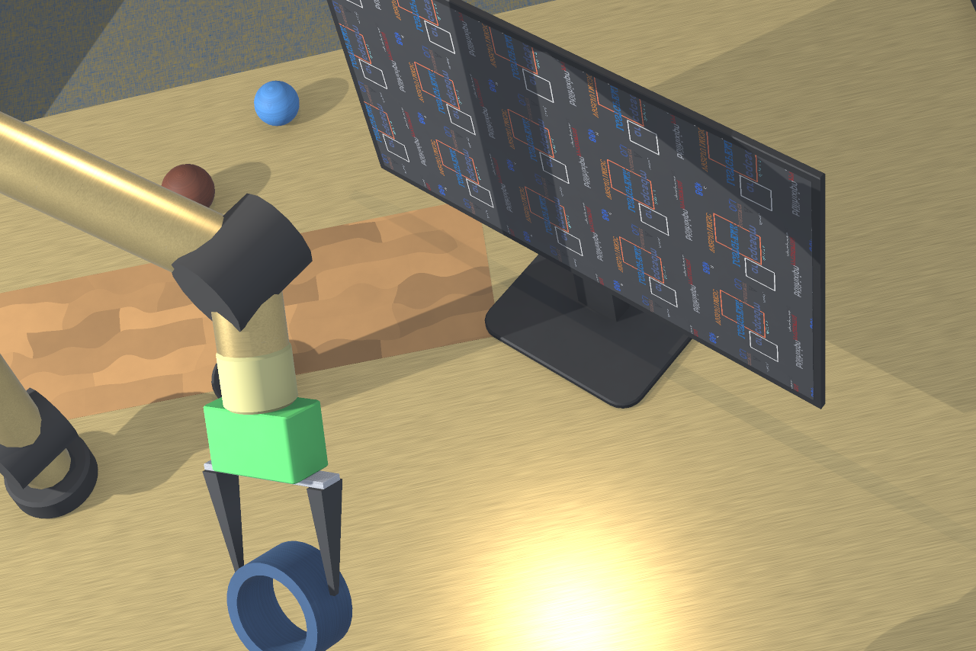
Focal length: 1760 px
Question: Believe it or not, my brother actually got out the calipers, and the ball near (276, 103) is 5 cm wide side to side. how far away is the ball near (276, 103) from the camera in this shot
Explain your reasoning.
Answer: Real size = 5.0 cm (from the question)
Opposite edges: (254, 103), (299, 103)
Size in the image = 299 - 254 = 45 px
Depth = focal length * real size / size in the image = 1760 * 5.0 / 45 = 195.6 cm
